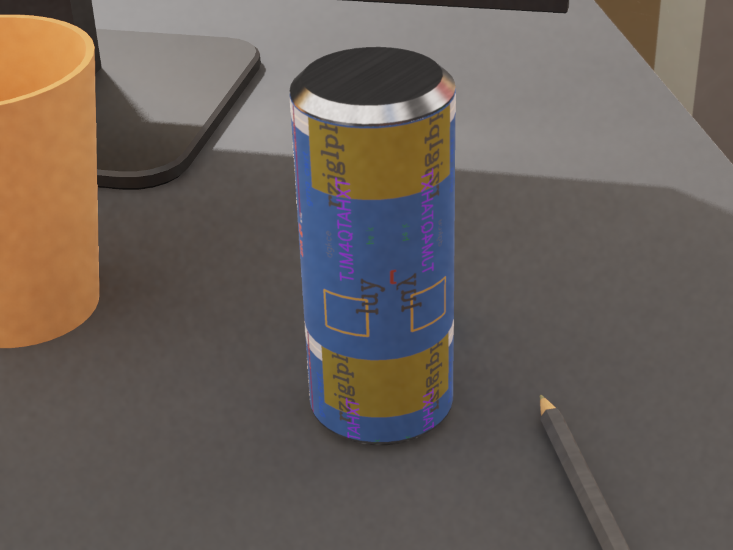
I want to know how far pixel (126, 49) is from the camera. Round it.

30 inches

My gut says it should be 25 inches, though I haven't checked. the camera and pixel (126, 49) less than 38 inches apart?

yep

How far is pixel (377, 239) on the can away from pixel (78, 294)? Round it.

7 inches

